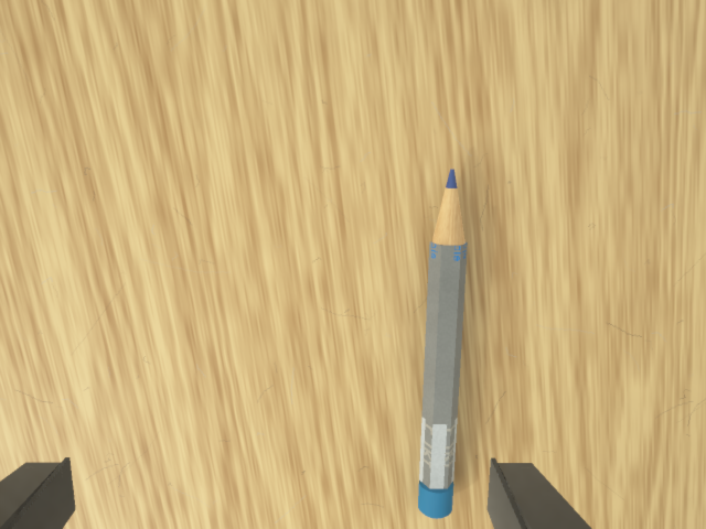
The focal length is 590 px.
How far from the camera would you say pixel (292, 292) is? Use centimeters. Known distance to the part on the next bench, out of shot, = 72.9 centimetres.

Around 18 centimetres.

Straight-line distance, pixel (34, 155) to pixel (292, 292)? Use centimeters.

They're about 8.4 centimetres apart.

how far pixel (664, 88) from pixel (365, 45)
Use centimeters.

About 8.4 centimetres apart.

